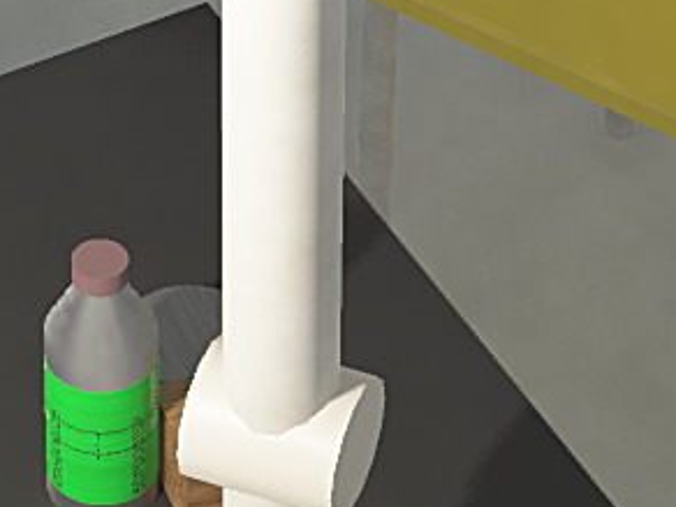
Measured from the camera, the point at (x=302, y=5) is 2.47 m away.
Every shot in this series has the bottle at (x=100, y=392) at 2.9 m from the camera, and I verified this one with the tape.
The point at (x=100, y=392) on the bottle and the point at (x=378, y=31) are 1.2 m apart.
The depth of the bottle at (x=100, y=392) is 2.9 m.
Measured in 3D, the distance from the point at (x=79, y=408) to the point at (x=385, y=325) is 0.24 m.
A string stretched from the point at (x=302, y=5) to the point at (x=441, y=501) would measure 0.55 m.
